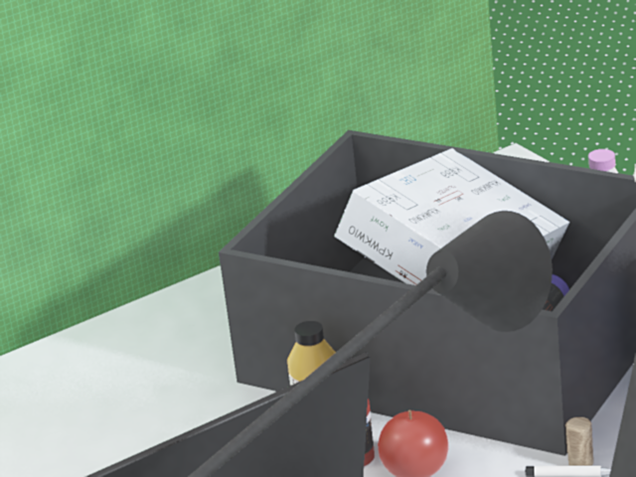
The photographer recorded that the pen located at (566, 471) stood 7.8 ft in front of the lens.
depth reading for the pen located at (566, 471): 7.8 ft
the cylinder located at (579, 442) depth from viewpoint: 7.8 ft
